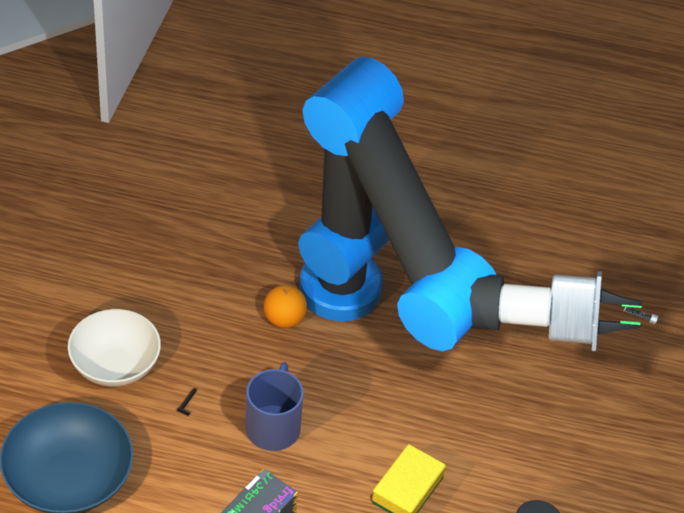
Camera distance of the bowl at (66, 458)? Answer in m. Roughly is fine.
I'd estimate 2.5m.
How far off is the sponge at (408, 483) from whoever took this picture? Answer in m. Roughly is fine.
It's 2.5m away.
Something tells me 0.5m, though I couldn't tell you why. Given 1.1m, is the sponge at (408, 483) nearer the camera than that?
no
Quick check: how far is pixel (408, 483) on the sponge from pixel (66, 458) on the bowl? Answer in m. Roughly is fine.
I'd say 0.5m.
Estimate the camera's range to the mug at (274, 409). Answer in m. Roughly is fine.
It's 2.6m away.
